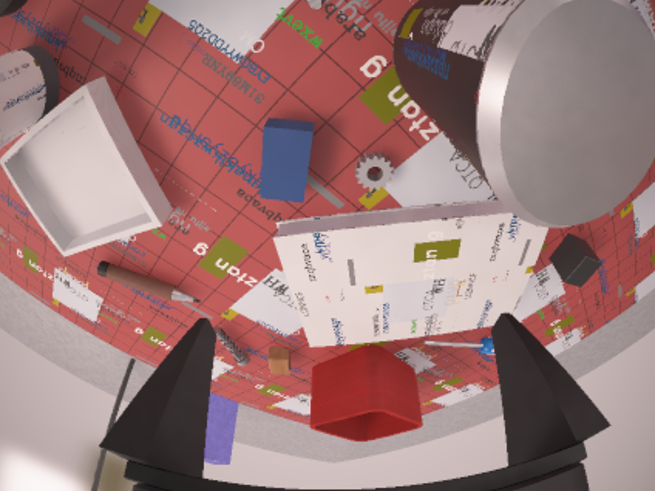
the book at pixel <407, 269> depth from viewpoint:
9 inches
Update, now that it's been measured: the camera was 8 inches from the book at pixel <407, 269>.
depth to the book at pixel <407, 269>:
8 inches
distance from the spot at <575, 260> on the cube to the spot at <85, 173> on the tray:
14 inches
